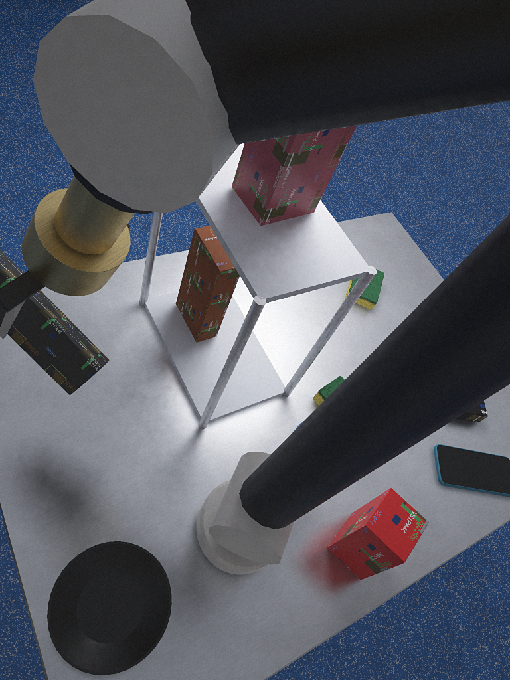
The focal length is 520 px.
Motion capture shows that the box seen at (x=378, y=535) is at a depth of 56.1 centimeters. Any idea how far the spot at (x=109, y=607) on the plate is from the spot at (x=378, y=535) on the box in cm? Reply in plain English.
It comes to 29.8 centimeters.

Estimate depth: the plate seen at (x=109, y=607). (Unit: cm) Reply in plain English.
Depth: 54.8 centimeters.

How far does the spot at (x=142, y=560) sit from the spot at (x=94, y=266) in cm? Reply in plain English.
I get 38 centimeters.

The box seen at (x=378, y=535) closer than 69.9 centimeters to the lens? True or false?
true

